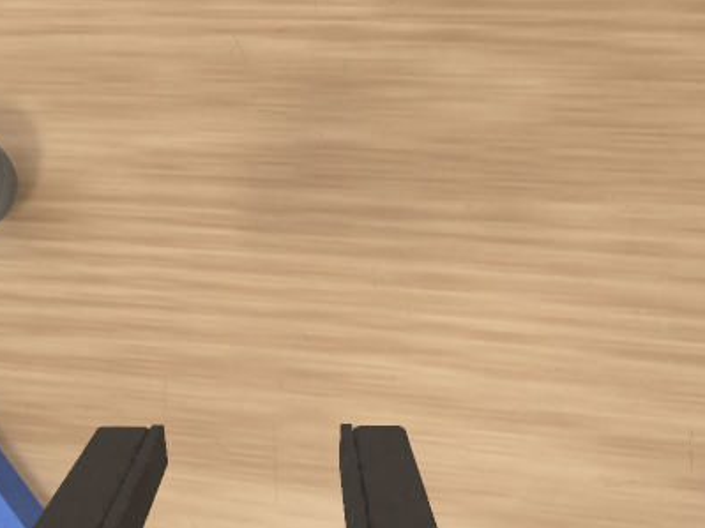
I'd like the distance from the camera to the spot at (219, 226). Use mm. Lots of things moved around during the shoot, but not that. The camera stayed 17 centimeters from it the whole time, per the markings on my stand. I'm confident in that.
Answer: 170 millimetres.
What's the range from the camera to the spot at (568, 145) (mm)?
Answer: Approximately 170 millimetres.
